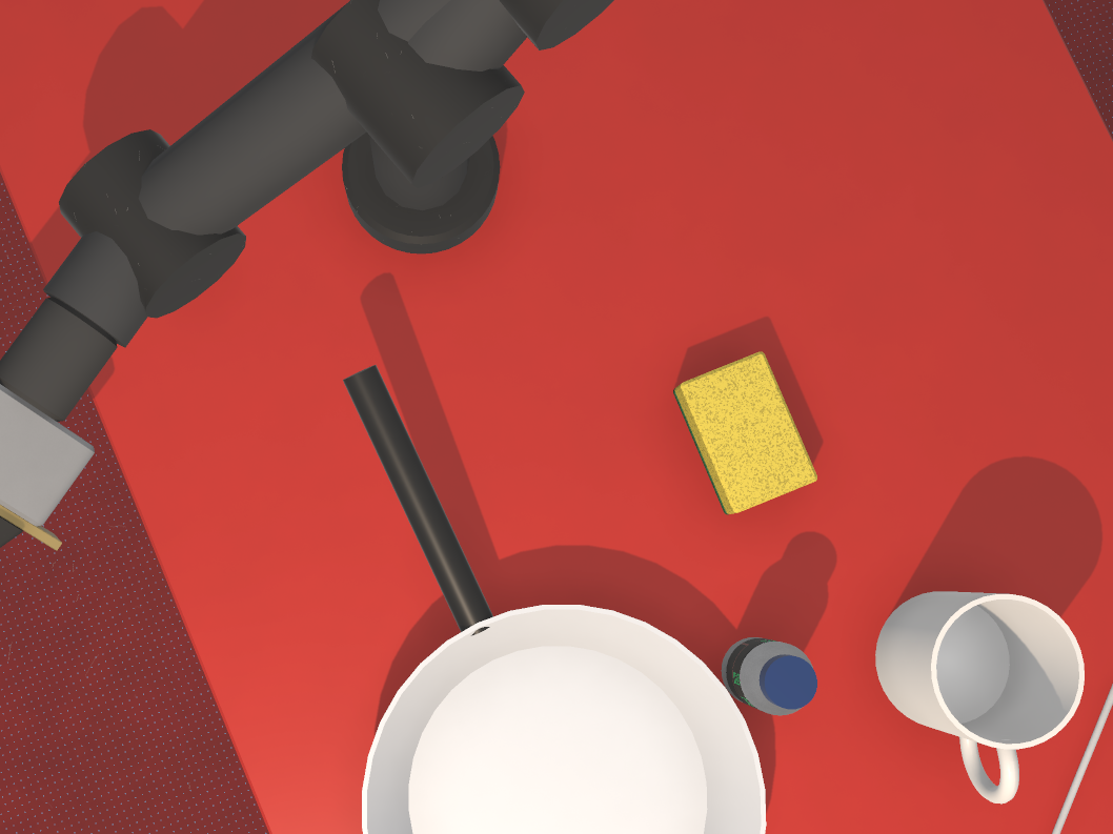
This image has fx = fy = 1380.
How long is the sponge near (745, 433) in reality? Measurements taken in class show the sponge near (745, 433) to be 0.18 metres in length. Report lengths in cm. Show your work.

Real size ≈ 18.0 cm (your figure)
So the length is 18.0 cm.
